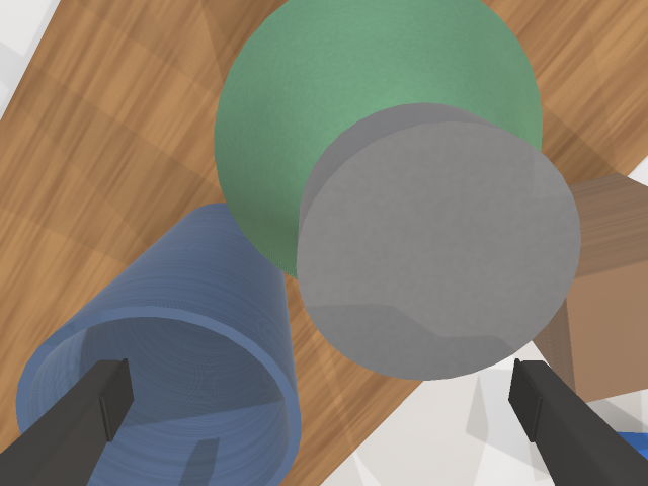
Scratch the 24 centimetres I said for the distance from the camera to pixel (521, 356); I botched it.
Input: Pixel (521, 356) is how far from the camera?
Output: approximately 26 centimetres
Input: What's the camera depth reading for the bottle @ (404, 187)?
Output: approximately 5 centimetres
